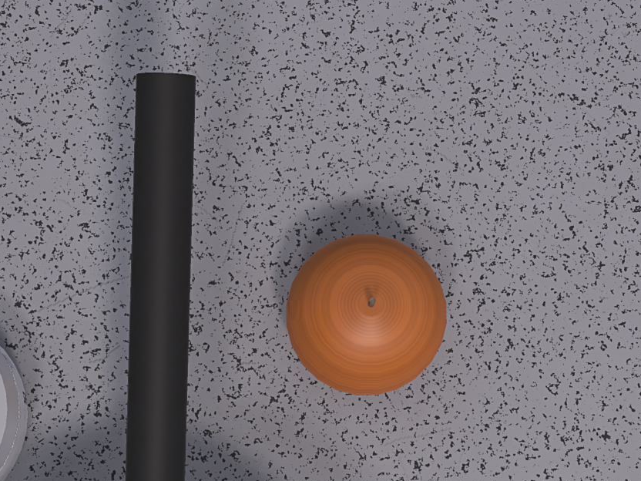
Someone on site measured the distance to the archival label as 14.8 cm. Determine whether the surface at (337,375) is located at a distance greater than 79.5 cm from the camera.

no

